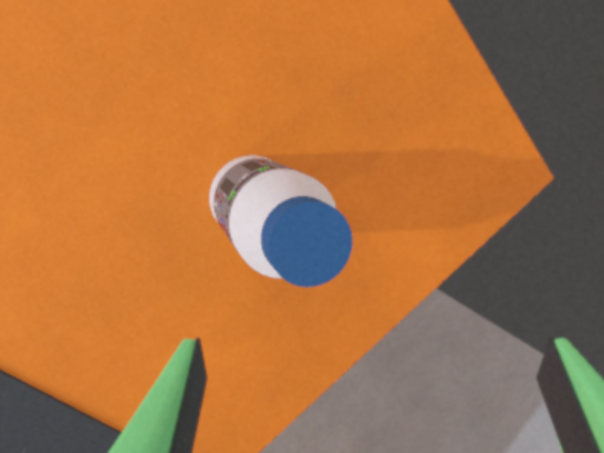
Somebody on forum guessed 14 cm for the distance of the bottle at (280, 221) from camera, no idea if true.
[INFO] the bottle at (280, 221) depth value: 19 cm.
